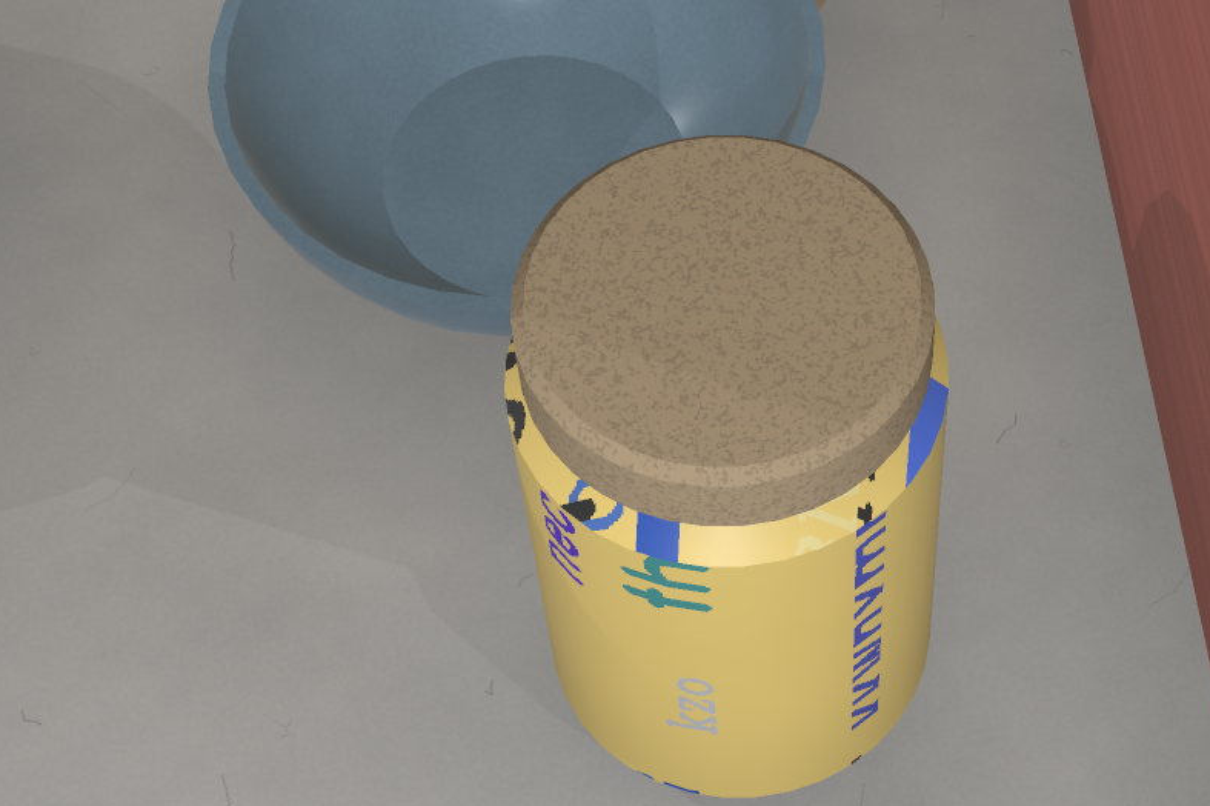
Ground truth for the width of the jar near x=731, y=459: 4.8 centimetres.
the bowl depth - 40.9 centimetres.
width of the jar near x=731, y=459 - 4.8 centimetres.
